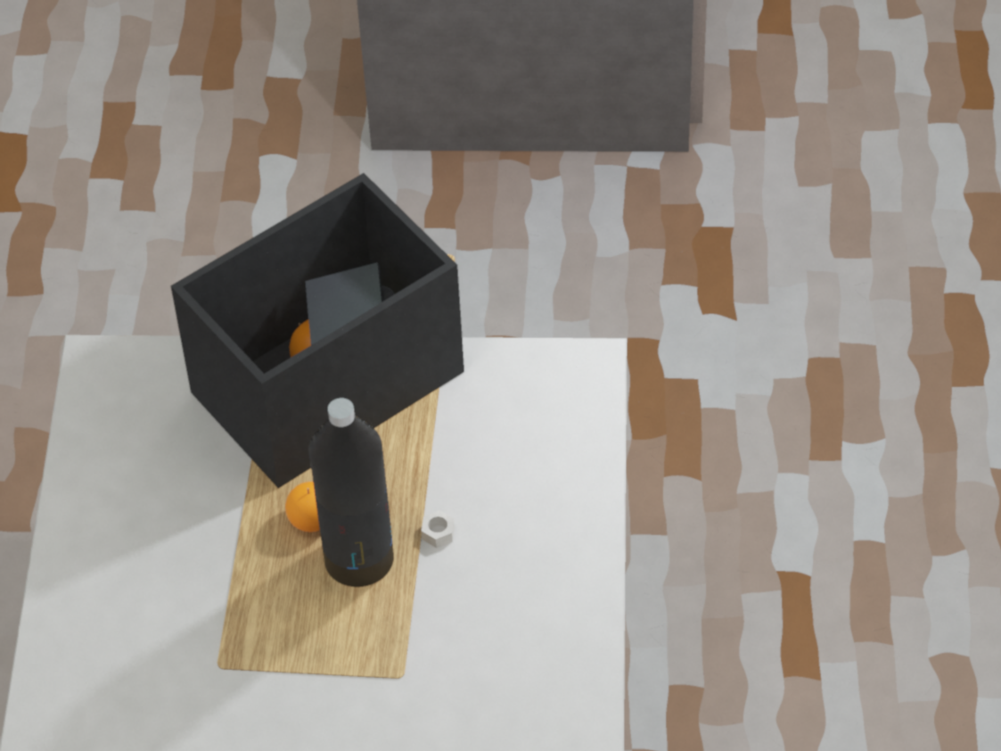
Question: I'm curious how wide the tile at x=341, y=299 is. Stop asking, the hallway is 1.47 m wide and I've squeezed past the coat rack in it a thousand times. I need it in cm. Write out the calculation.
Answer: Distance: about 370.9 cm
Endpoints: (308, 312), (382, 293)
Size in the image = sqrt((382 - 308)^2 + (312 - 293)^2) = 76 px
Focal length: about 2890 px
Real size = distance * size in the image / focal length = 370.9 * 76 / 2890 = 9.8 cm
